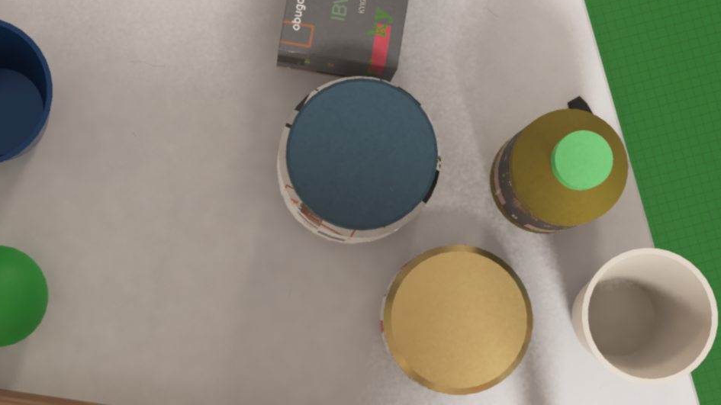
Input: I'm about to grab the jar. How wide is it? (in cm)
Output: 8.8 cm
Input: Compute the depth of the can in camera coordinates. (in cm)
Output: 103.4 cm
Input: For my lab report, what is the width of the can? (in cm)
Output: 8.6 cm
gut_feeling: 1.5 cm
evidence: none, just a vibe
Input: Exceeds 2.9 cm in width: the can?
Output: Yes
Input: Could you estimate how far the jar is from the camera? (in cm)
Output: 98 cm
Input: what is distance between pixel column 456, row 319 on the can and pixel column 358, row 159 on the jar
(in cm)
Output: 12.1 cm
